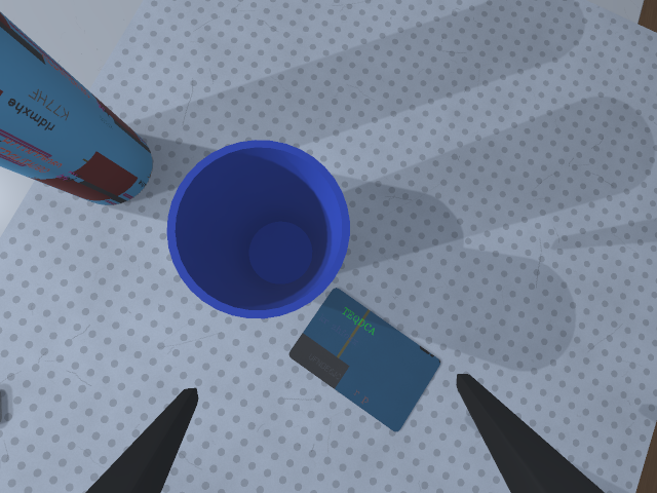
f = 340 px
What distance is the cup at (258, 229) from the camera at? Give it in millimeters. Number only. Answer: 218
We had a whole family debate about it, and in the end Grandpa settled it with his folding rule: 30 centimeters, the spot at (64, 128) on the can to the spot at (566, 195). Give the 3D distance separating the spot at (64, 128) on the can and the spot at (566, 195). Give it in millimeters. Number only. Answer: 300
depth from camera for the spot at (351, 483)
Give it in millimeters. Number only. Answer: 209
